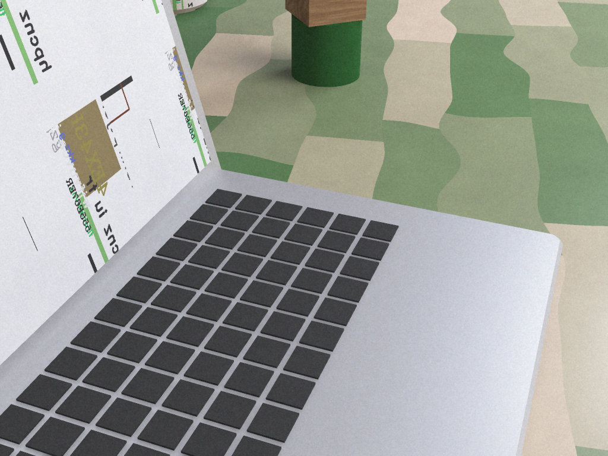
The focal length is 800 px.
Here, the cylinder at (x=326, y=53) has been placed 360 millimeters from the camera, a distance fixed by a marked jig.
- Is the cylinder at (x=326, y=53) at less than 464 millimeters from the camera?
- yes
